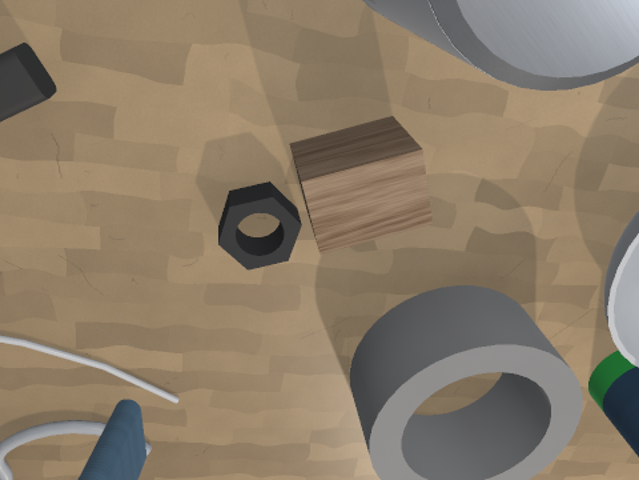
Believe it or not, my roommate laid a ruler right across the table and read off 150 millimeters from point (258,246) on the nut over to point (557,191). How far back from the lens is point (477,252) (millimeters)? 294
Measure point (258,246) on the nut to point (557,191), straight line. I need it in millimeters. 150
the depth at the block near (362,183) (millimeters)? 217
